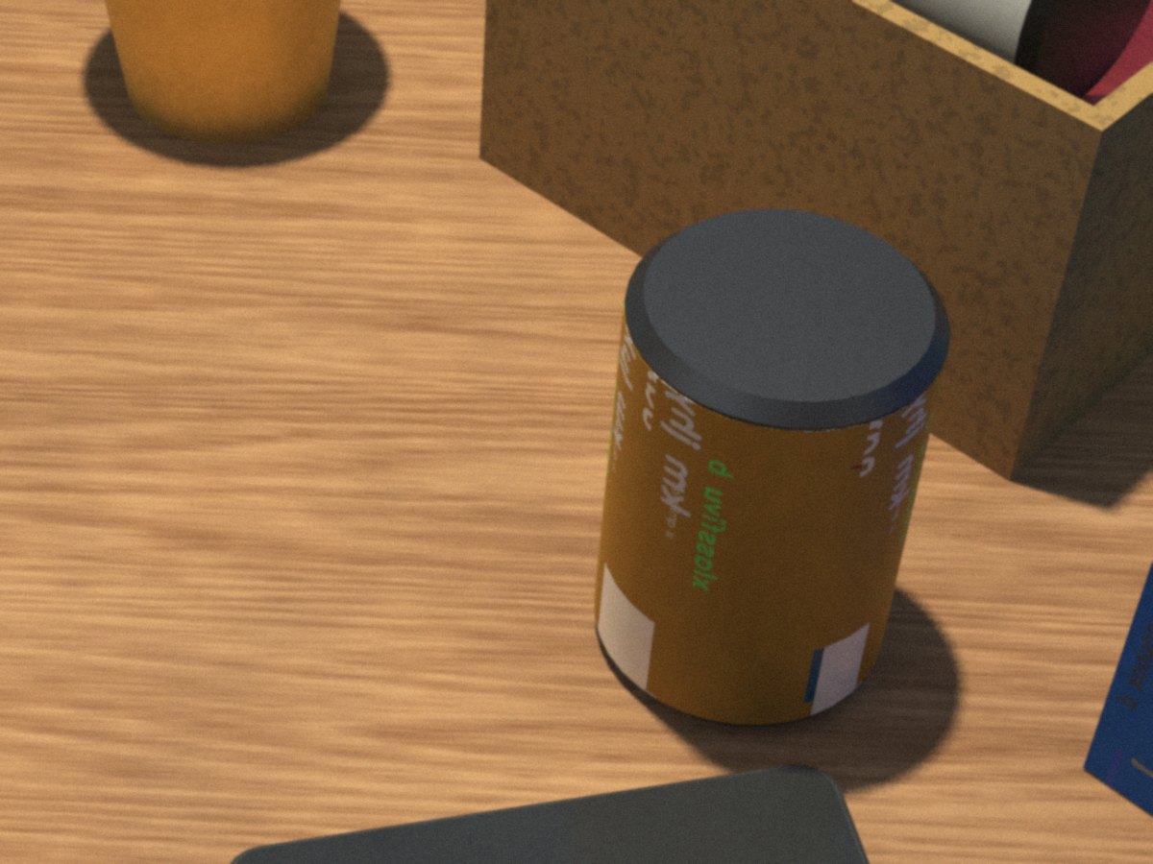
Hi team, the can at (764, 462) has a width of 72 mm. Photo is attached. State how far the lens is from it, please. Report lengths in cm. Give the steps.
Actual size = 7.2 cm (from the question)
Edges: (610, 433), (913, 502)
Apparent size = sqrt((913 - 610)^2 + (502 - 433)^2) = 311 px
Focal length: about 2410 px
Distance from the camera = focal length * actual size / apparent size = 2410 * 7.2 / 311 = 55.8 cm
